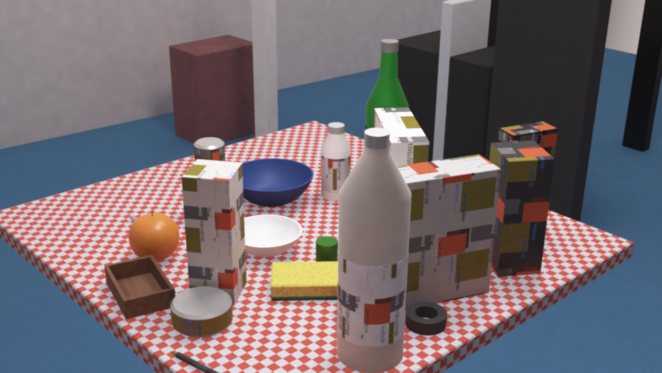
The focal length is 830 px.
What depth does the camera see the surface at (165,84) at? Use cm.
433.6
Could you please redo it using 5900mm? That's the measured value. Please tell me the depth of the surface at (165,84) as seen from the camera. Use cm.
590
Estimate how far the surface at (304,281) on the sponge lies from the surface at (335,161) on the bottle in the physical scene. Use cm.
47.5
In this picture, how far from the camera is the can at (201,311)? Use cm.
153.2
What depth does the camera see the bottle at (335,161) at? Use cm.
205.7
